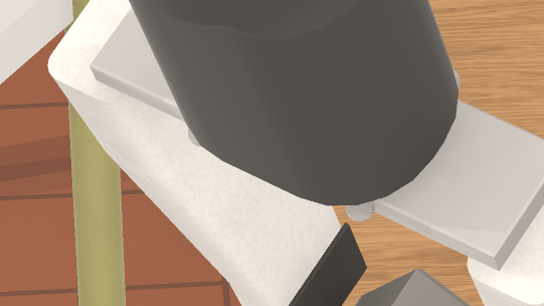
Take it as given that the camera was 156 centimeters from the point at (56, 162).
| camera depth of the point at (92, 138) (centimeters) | 133.9 |
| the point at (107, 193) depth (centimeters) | 135.3 |
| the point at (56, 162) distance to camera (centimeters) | 156 |
